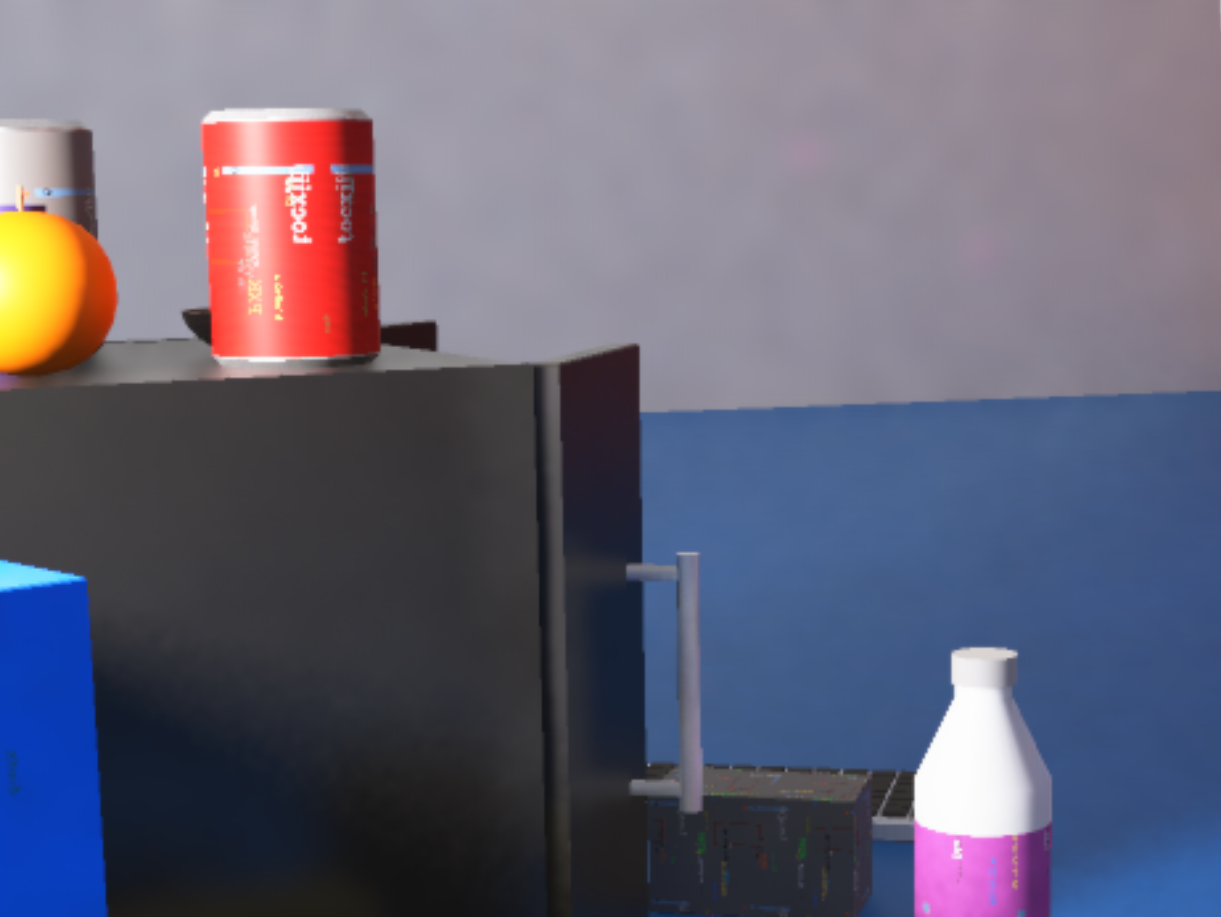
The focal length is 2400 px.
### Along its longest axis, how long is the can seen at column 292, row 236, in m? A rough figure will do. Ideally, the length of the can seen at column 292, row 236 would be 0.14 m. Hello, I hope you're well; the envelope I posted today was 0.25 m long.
0.11 m

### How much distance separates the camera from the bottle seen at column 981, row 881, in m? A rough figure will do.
1.08 m

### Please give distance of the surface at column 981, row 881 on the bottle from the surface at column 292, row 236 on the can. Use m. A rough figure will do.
0.42 m

